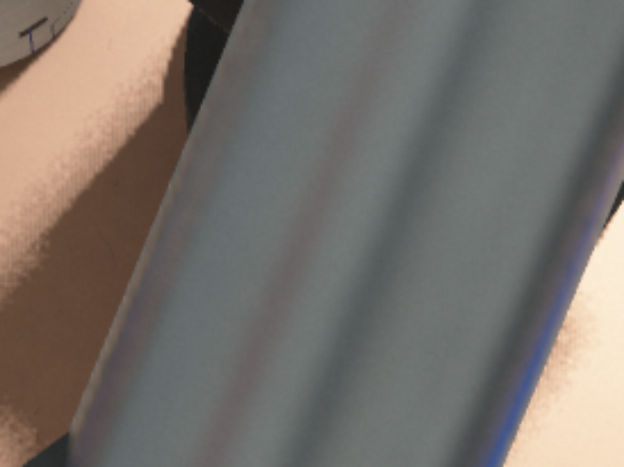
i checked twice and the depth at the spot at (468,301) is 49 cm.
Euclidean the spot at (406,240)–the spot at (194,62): 28.2 cm
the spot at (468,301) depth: 49 cm
